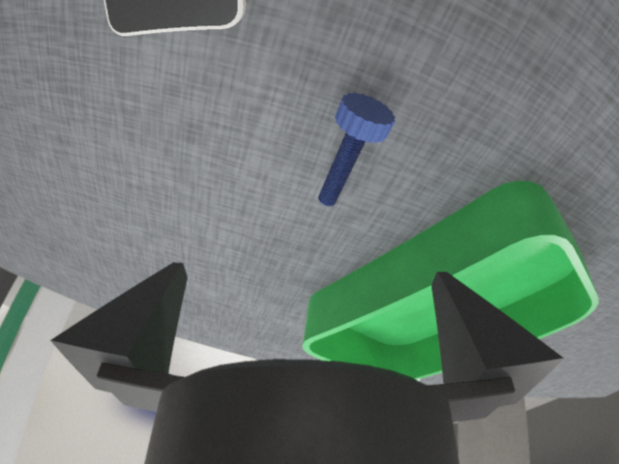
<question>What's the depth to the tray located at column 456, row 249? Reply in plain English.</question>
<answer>I'd say 208 mm.</answer>
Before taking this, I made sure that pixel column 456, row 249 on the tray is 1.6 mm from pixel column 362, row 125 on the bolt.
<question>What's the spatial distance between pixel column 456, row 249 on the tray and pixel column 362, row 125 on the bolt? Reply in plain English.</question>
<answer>About 107 mm, going by the photo. Is 1.6 mm a typo?</answer>
